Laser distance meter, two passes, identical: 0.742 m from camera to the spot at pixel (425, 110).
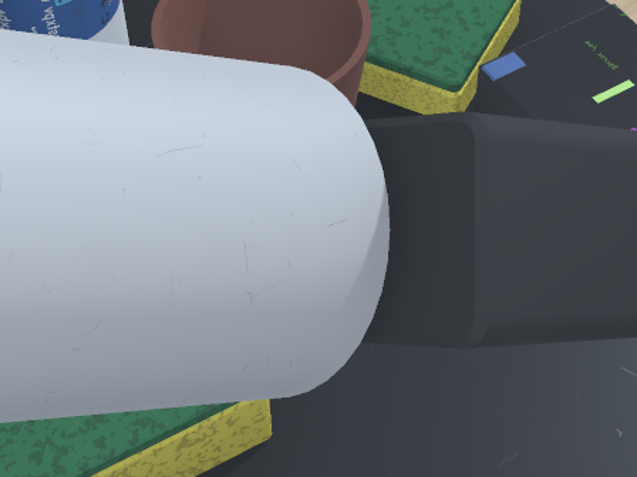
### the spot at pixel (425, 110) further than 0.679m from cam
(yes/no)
Yes.

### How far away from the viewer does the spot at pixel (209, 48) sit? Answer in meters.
0.699m.

